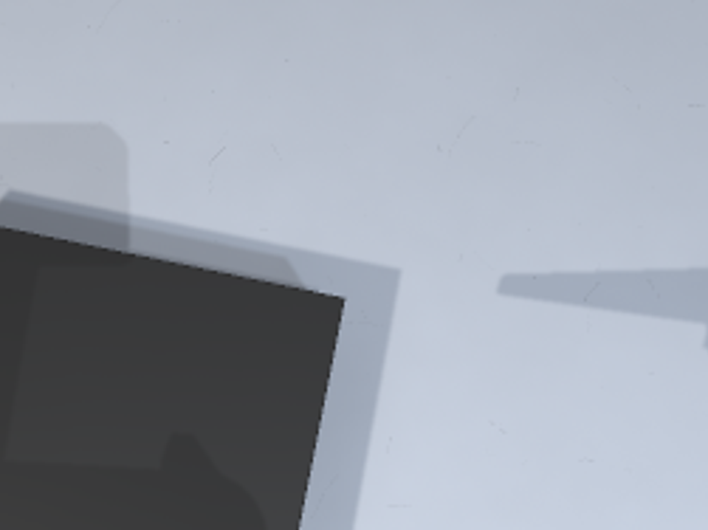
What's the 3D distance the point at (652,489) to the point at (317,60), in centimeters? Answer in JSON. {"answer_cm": 22.5}
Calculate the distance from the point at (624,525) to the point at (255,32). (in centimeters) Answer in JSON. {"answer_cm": 25.7}
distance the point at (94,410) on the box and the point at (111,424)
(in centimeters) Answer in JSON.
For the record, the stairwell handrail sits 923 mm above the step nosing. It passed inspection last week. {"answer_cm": 0.8}
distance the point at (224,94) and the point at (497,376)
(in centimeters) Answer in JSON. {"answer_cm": 16.8}
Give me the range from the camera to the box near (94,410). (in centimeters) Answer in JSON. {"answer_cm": 32}
